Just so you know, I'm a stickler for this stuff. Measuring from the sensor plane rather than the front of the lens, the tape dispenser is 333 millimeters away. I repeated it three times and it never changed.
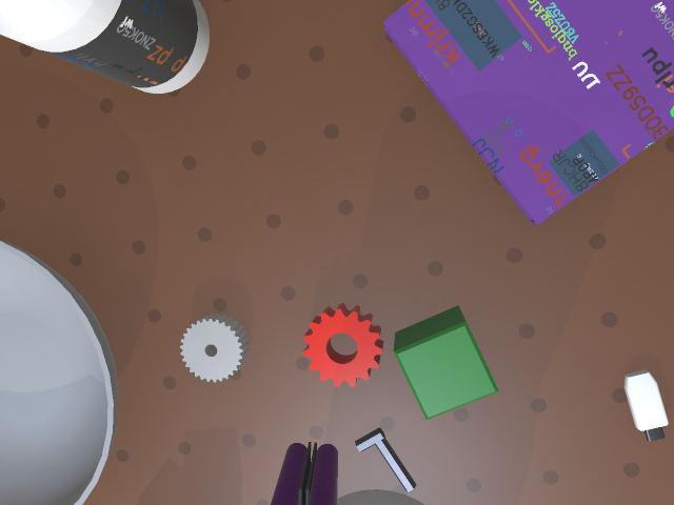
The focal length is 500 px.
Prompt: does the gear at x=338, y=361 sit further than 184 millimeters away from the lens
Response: yes

